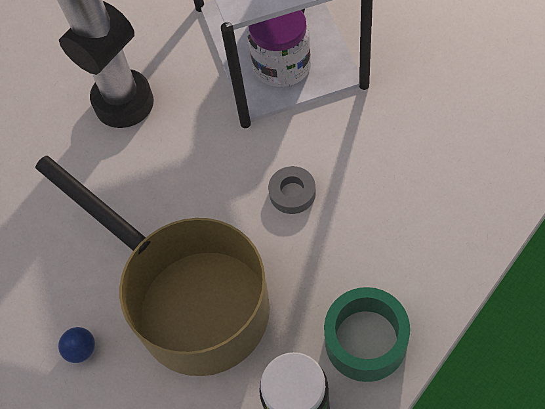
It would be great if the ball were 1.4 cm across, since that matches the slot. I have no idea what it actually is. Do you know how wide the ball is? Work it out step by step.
Depth ≈ 97.8 cm
Edge pixels: (58, 344), (94, 344)
Size in the image = 94 − 58 = 36 px
Focal length ≈ 810 px
Physical size = depth × size in the image / focal length = 97.8 × 36 / 810 = 4.3 cm
